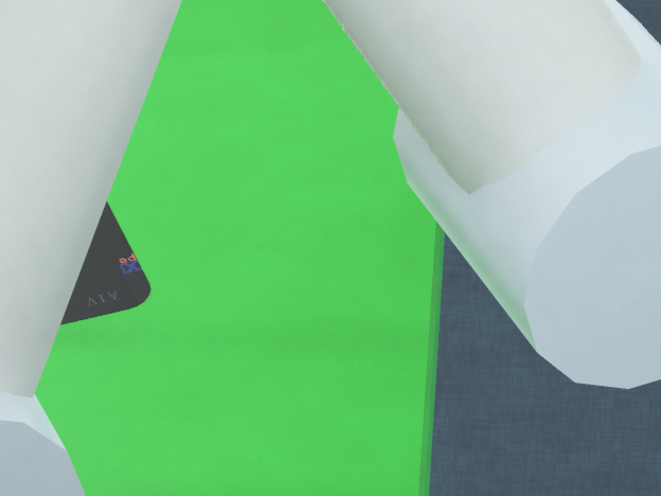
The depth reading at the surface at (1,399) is 39.8 inches.
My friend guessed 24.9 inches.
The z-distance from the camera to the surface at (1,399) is 39.8 inches.
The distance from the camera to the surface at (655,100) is 39.4 inches.
